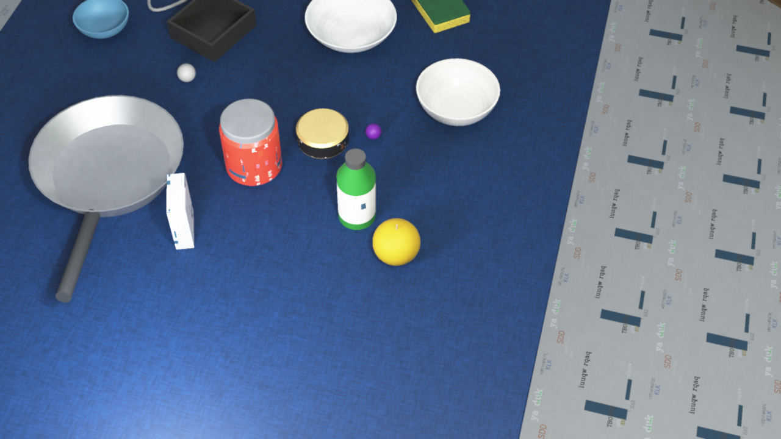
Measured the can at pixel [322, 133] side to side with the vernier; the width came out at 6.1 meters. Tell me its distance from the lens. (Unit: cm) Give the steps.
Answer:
6.1 meters can't be right, so I'll go by the picture.
True size ≈ 8.3 cm
Endpoints: (296, 133), (348, 133)
Size in pixels = 348 − 296 = 52 px
Focal length ≈ 1080 px
Depth = focal length × true size / size in pixels = 1080 × 8.3 / 52 = 172.4 cm
